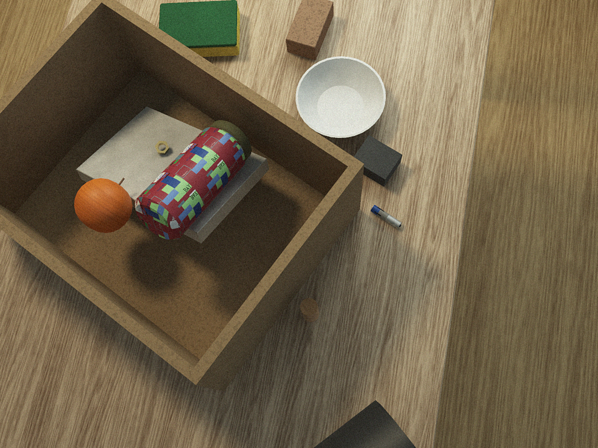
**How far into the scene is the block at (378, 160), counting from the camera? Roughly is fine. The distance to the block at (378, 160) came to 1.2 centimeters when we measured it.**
That 1.2 centimeters doesn't fit this picture. I'd estimate 89 centimeters.

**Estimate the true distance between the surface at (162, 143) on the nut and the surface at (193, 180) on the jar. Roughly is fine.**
Approximately 14 centimeters

